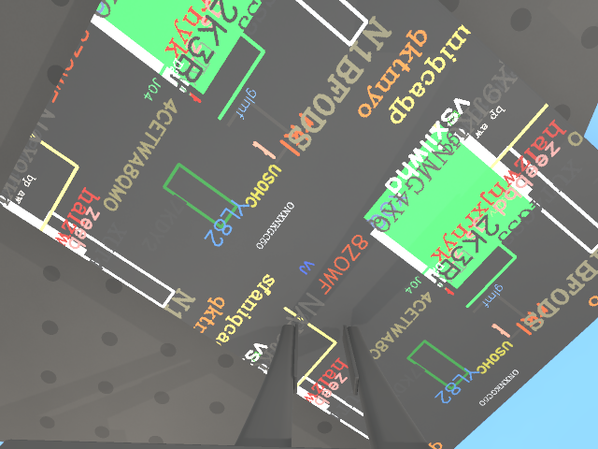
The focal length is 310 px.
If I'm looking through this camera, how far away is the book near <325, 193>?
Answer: The depth is 11.7 centimetres.
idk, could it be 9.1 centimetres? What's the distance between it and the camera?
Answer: Roughly 11.7 centimetres.
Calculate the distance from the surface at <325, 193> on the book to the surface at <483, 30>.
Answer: Roughly 8.5 centimetres.
